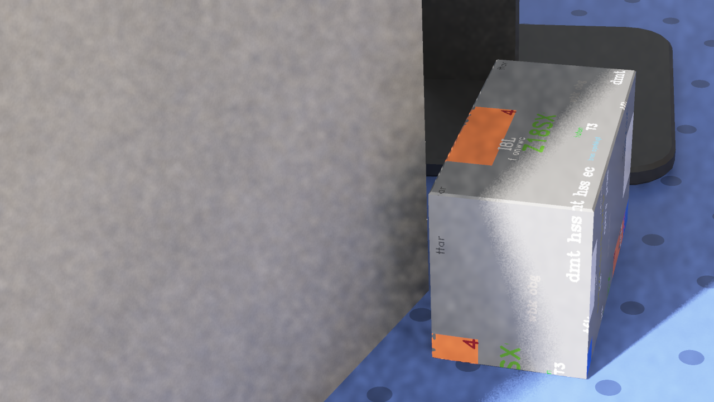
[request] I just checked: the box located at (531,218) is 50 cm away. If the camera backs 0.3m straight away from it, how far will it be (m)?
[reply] 0.8
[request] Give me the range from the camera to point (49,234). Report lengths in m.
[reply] 0.366
